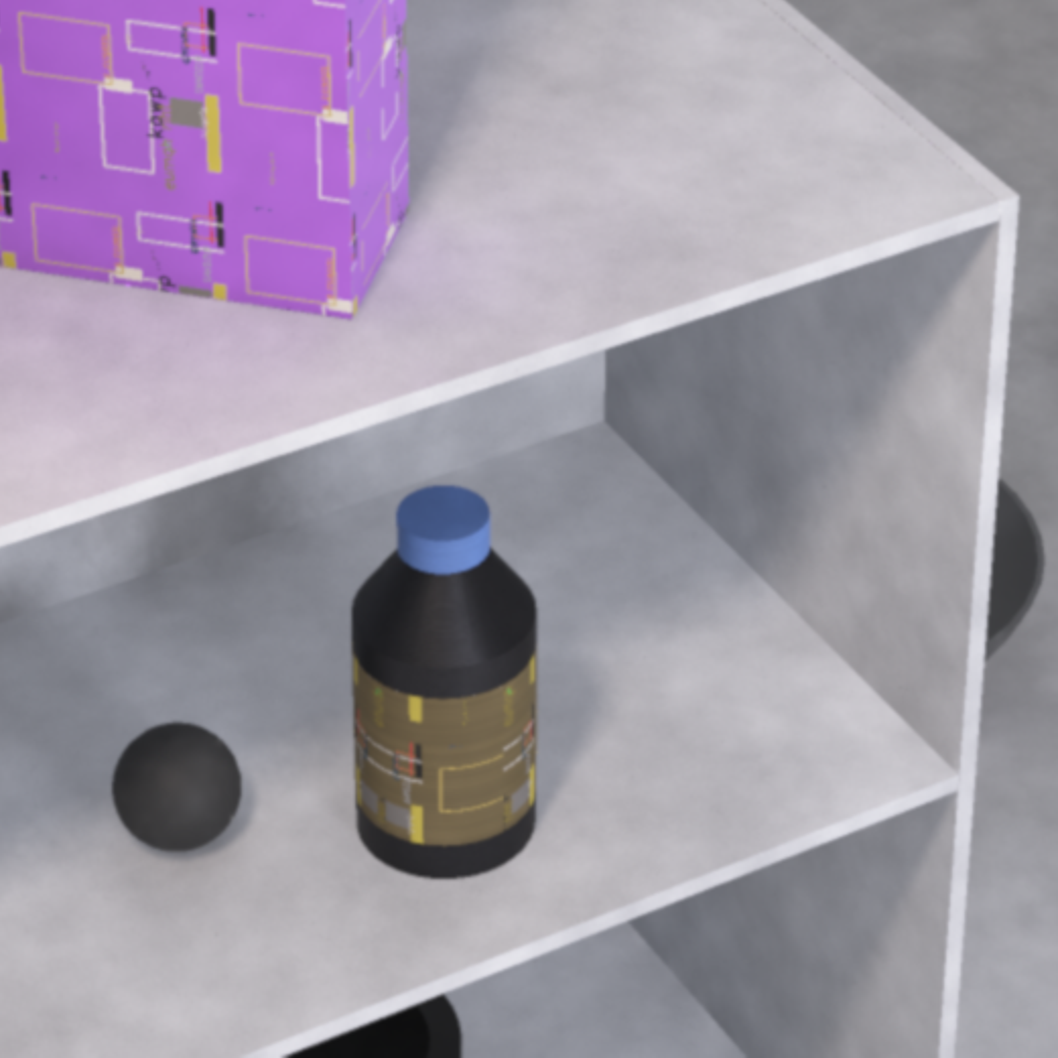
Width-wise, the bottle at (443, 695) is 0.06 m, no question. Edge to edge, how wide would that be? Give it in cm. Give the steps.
Actual span = 6.0 cm (from the question)
Answer: 6.0 cm
